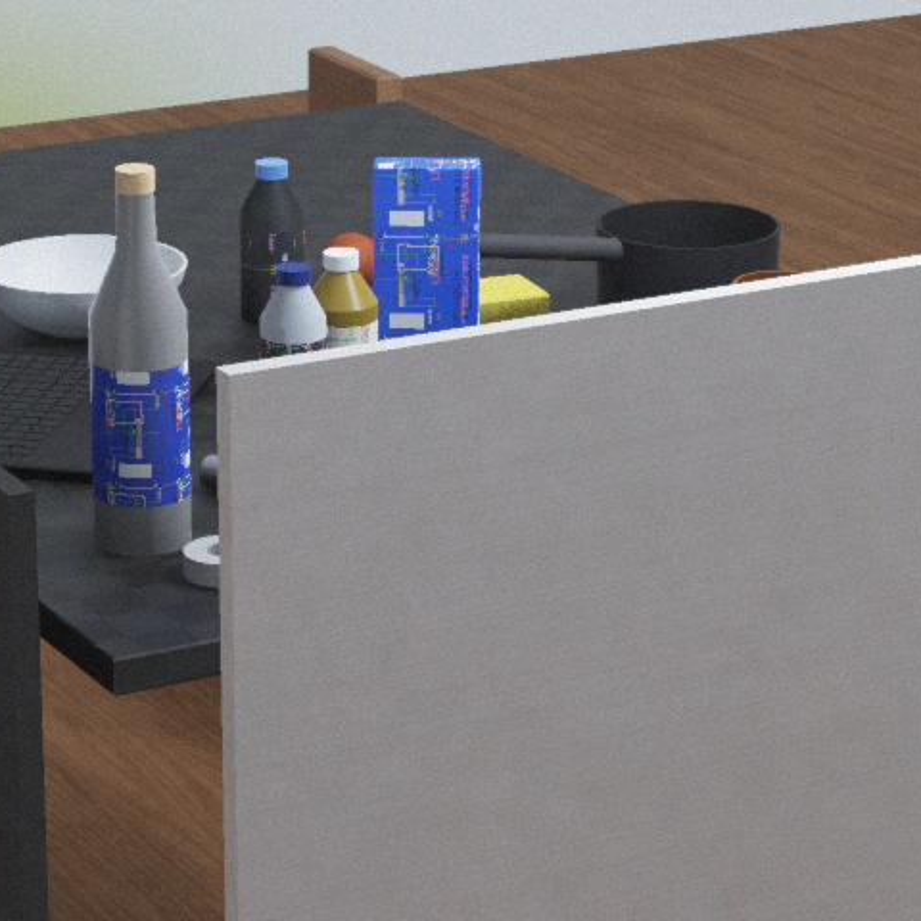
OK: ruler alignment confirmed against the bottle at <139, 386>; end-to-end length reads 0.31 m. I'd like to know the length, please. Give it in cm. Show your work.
True size = 31.0 cm (your figure)
Answer: 31.0 cm
